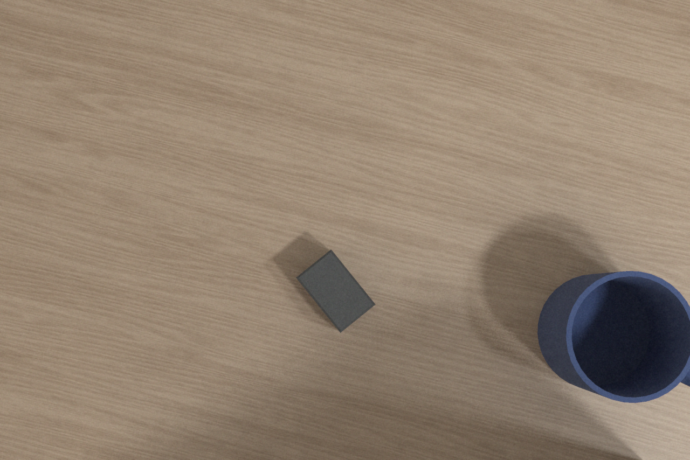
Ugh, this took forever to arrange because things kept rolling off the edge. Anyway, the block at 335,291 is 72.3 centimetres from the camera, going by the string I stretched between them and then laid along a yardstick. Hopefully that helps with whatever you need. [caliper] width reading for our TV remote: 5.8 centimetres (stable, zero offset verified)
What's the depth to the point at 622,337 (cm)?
75.3
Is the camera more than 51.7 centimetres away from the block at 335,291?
Yes.
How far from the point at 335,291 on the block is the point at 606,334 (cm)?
18.2
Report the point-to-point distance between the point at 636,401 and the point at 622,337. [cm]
9.7
